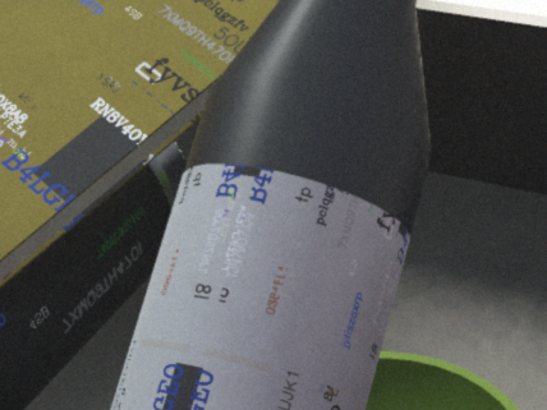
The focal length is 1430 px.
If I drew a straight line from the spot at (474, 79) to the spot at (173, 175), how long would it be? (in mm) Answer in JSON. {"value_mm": 116}
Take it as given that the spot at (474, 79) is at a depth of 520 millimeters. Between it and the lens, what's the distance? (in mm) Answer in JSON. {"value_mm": 520}
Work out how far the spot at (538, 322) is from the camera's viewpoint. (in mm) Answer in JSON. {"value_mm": 477}
